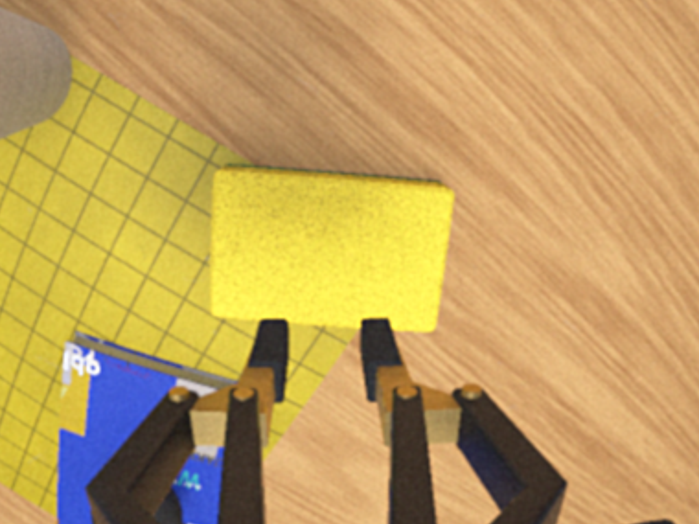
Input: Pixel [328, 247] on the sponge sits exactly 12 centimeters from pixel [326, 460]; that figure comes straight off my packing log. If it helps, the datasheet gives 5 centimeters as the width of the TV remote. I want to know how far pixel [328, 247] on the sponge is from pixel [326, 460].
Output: 12 centimeters.
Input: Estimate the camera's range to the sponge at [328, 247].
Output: 21.2 centimeters.
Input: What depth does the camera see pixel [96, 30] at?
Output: 20.3 centimeters.
